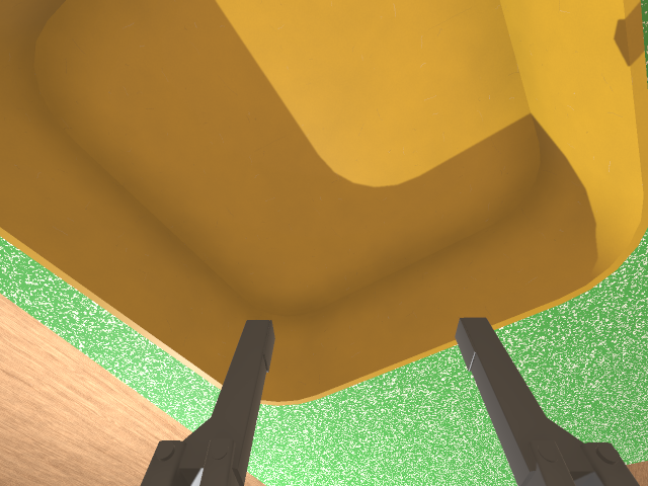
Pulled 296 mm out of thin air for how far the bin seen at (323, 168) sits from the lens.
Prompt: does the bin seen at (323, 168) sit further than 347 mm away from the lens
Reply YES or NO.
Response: NO

